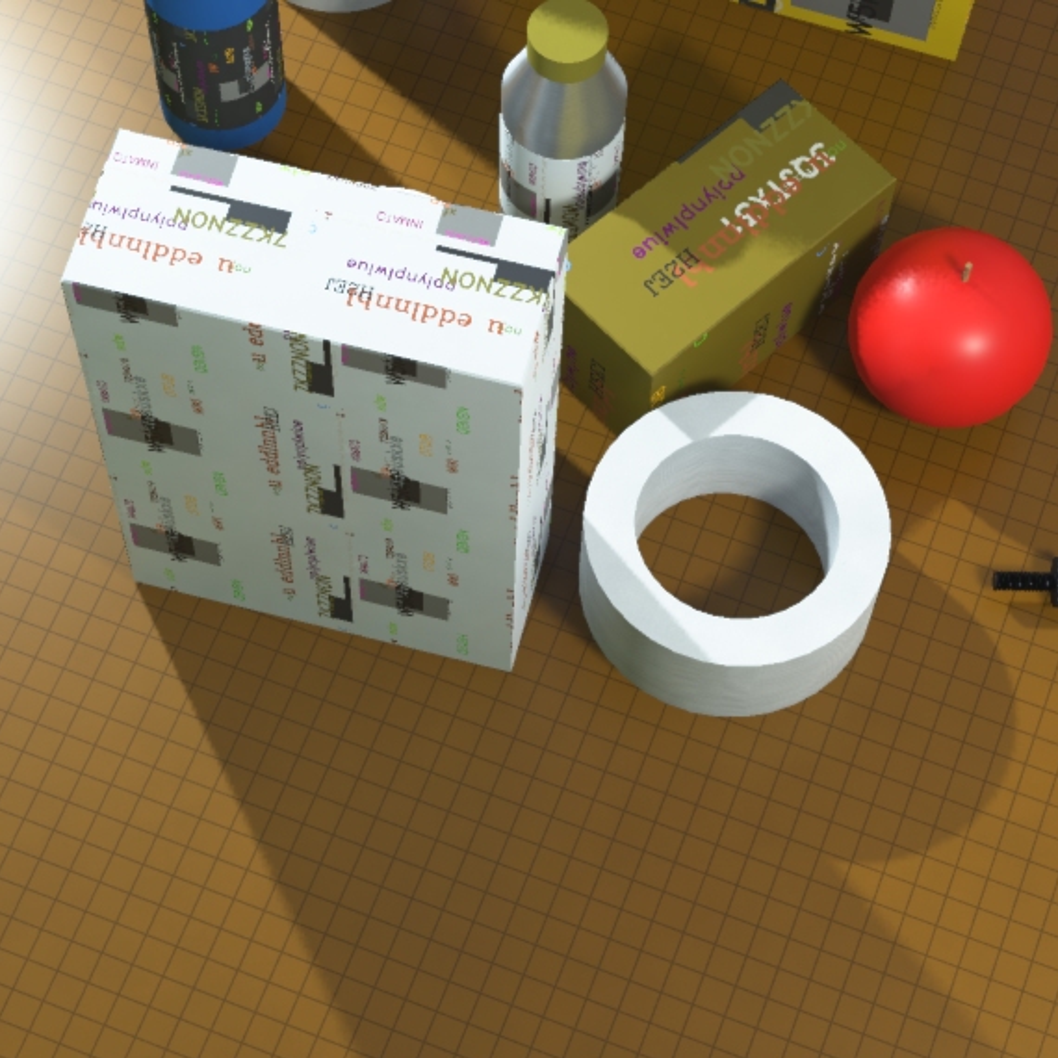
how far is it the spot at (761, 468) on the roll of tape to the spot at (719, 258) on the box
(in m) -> 0.081
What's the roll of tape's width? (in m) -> 0.11
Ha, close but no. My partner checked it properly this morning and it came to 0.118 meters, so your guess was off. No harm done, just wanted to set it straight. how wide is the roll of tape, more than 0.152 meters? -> No
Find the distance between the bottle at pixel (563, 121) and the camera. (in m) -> 1.134
